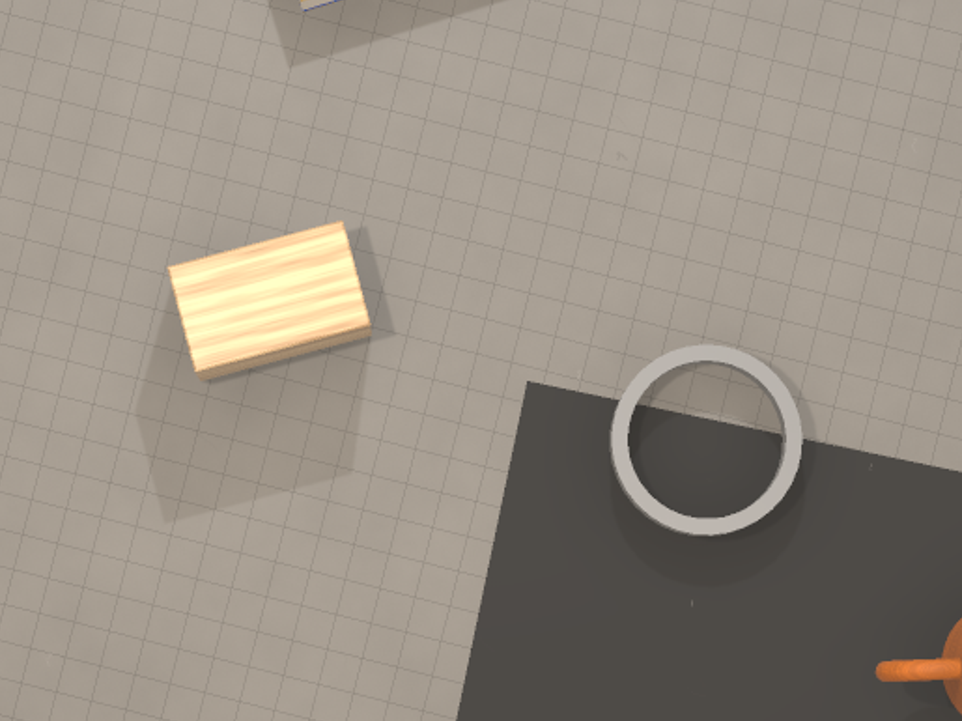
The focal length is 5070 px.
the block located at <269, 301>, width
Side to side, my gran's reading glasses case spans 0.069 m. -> approx. 0.06 m
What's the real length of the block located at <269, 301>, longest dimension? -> approx. 0.08 m
